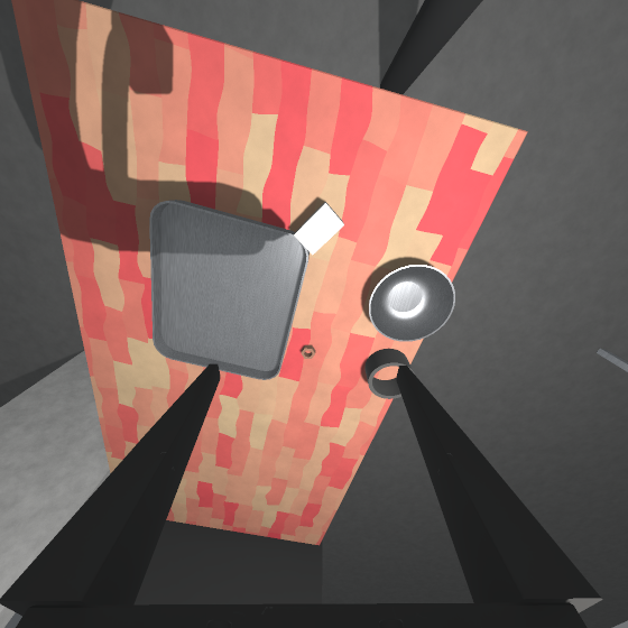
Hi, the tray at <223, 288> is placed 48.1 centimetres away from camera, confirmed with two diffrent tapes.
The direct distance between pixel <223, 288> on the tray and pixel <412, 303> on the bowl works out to 35.3 centimetres.
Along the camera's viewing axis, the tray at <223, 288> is 48.1 centimetres out.
